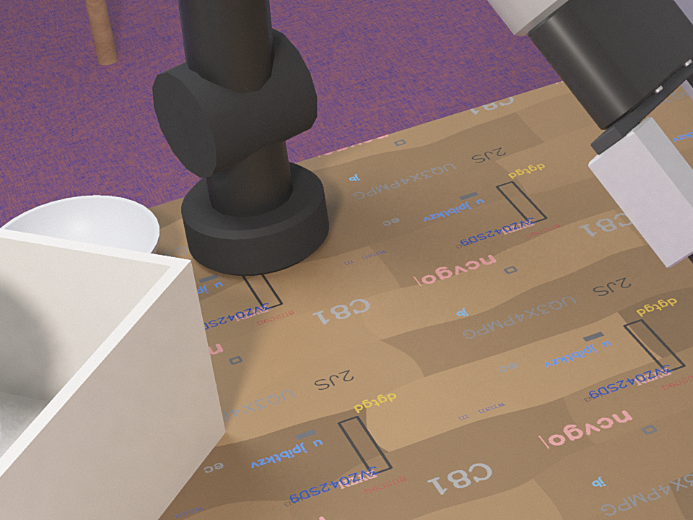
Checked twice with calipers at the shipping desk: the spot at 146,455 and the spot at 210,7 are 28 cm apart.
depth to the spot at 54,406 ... 103.5 cm
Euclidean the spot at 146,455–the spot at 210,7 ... 28 cm
